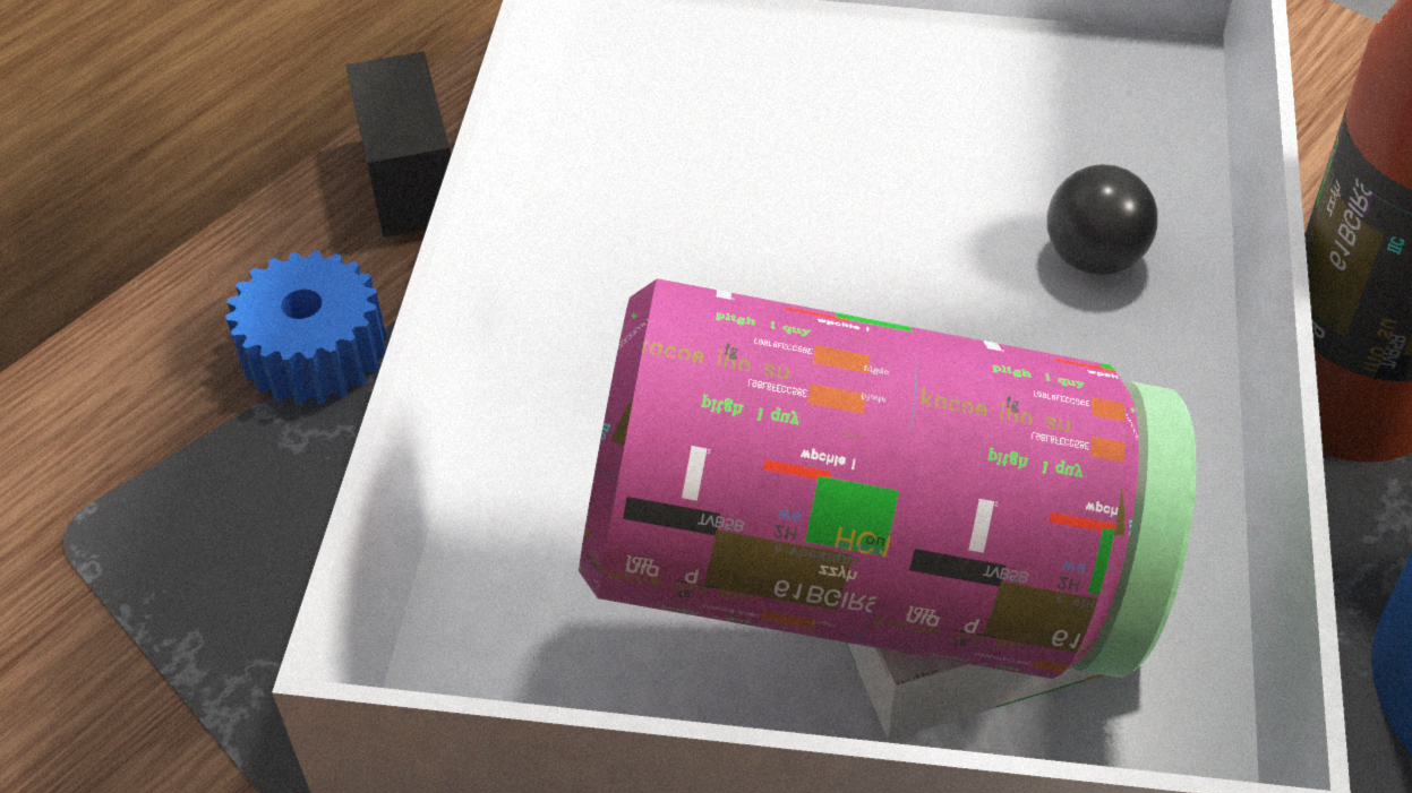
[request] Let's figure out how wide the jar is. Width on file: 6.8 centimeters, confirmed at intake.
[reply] 6.8 centimeters
